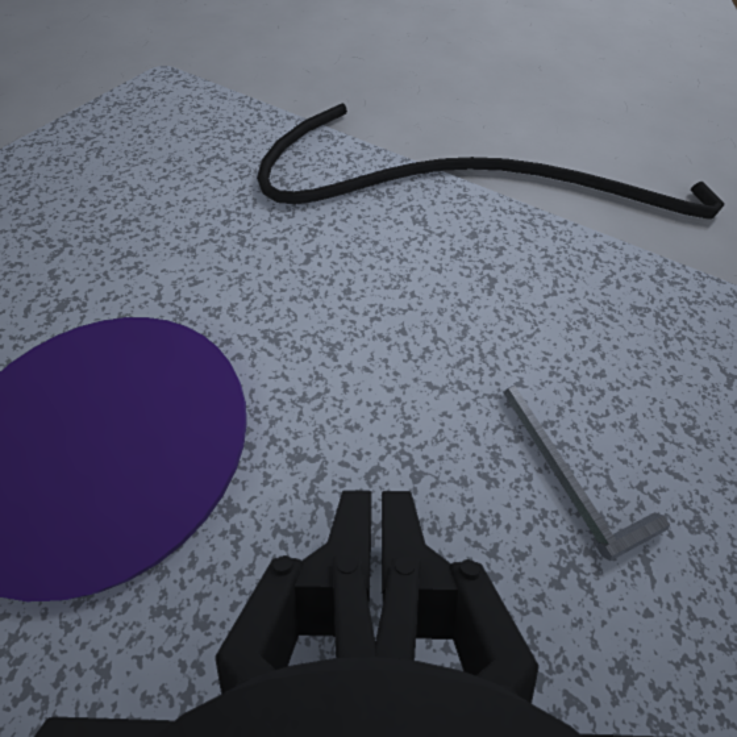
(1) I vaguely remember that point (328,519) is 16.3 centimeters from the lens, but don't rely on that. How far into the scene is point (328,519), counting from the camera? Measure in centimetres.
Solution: 12.9 centimeters
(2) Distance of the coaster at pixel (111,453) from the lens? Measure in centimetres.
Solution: 13.3 centimeters
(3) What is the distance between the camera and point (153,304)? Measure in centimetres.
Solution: 17 centimeters
